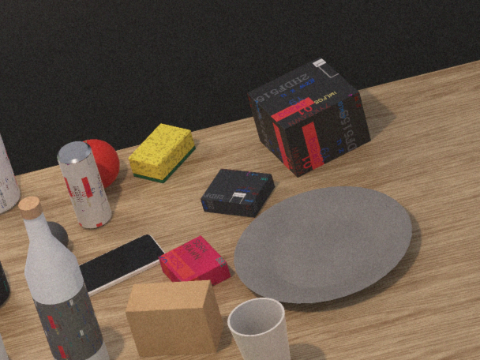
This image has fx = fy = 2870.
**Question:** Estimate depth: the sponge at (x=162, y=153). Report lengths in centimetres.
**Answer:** 439 centimetres.

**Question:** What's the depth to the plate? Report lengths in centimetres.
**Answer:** 417 centimetres.

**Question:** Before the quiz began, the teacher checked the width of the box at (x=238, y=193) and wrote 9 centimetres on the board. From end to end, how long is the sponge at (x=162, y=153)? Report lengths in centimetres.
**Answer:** 10 centimetres.

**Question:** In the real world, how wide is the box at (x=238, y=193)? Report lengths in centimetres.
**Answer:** 9 centimetres.

